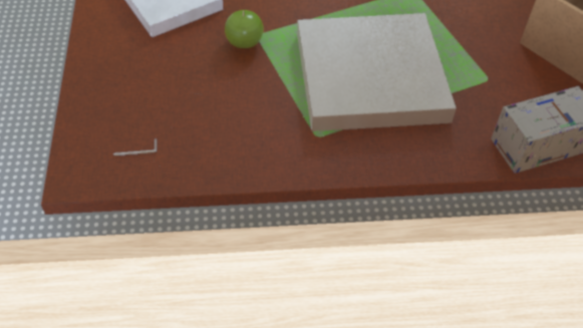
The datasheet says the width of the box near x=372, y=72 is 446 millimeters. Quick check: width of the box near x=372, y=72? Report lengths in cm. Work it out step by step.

Actual span ≈ 44.6 cm (from the question)
No estimate is needed, so the answer is 44.6 cm.
